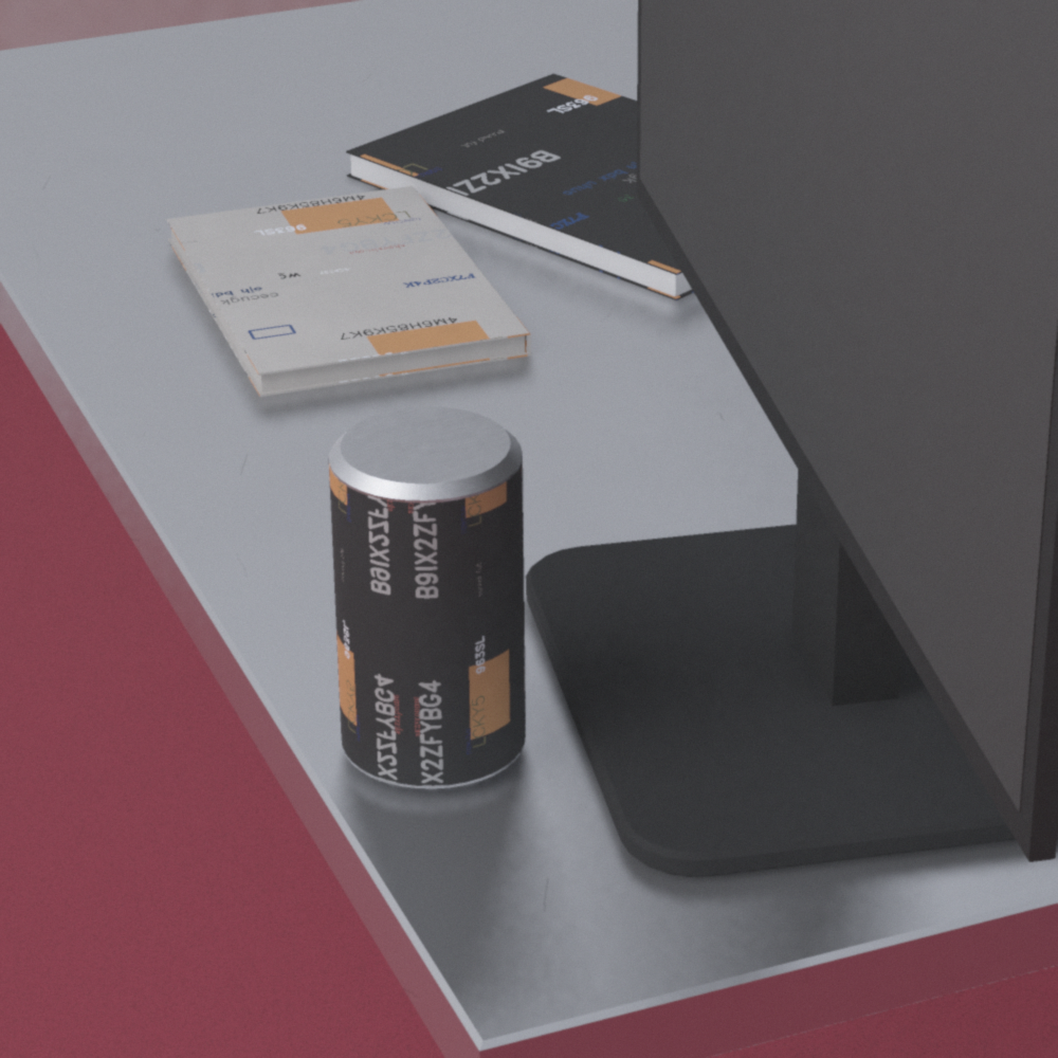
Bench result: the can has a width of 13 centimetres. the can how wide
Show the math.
Physical size = 13.0 cm, as given
There's nothing to calculate: the width is 13.0 cm.
